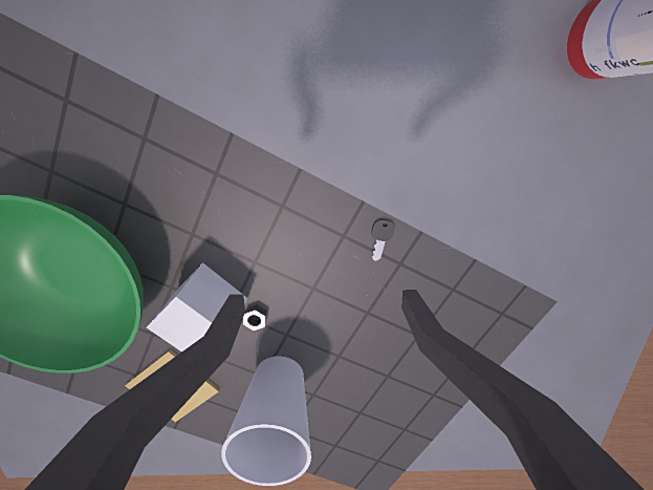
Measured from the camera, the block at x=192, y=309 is 9.4 in away.
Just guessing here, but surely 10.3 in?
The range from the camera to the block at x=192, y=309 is 9.4 in.
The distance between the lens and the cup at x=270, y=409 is 10.2 in.
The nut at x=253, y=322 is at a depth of 12.1 in.
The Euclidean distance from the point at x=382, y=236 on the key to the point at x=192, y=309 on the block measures 6.3 in.
